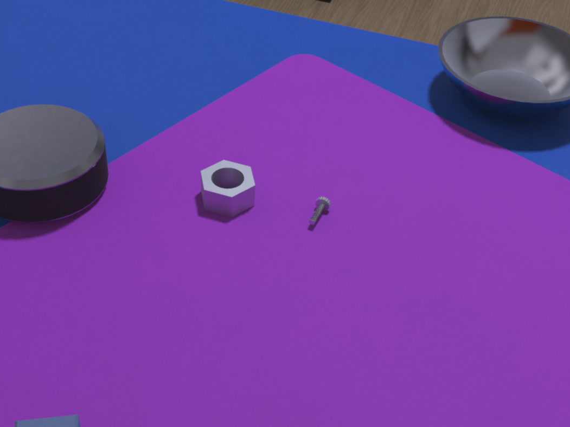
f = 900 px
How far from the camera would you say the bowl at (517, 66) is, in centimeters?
69.8
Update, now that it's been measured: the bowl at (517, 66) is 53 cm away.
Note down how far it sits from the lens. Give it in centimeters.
53
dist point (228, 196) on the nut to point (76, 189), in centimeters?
7
